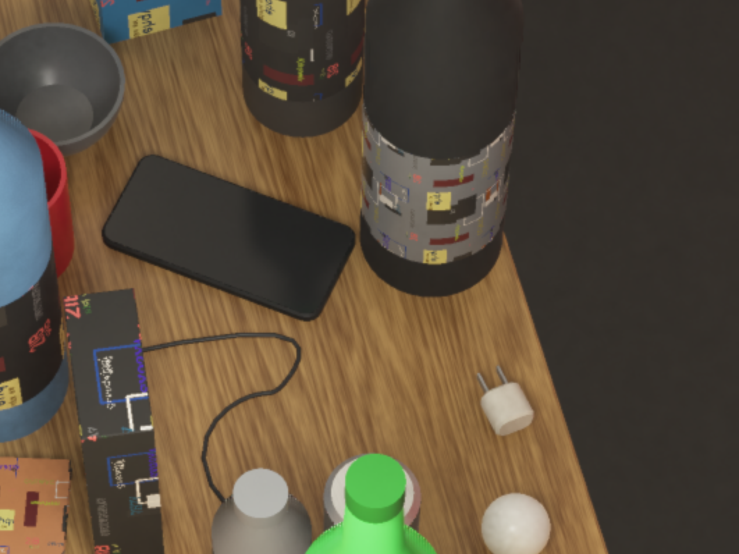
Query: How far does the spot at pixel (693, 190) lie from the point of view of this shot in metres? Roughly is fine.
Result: 3.1 m
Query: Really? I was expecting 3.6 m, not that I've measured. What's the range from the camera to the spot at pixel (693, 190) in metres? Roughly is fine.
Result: 3.1 m
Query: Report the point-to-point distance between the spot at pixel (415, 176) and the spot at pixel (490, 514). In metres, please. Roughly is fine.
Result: 0.2 m
